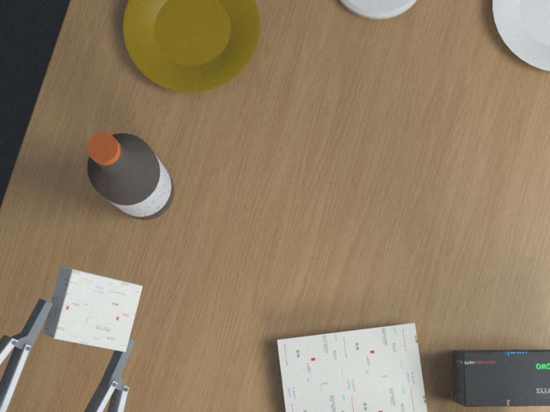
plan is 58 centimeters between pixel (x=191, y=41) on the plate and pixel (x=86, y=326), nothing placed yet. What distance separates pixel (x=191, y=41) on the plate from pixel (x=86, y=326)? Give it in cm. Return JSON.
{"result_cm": 46.3}

